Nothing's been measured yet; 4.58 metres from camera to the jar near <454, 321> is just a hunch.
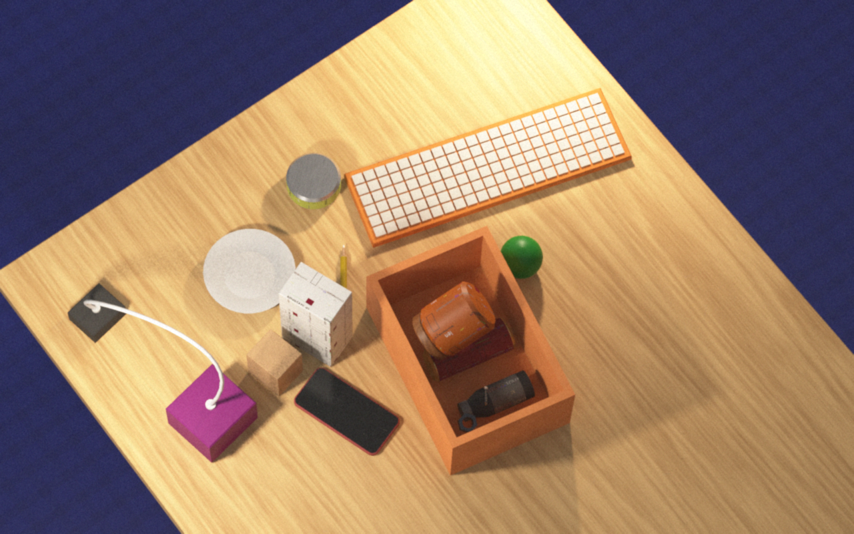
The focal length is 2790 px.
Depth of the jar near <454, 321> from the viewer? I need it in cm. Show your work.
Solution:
Actual size ~ 11.6 cm
Endpoints: (421, 342), (485, 299)
Size in pixels = sqrt((485 - 421)**2 + (342 - 299)**2) = 77 px
Distance from the camera = focal length * actual size / size in pixels = 2790 * 11.6 / 77 = 420.3 cm
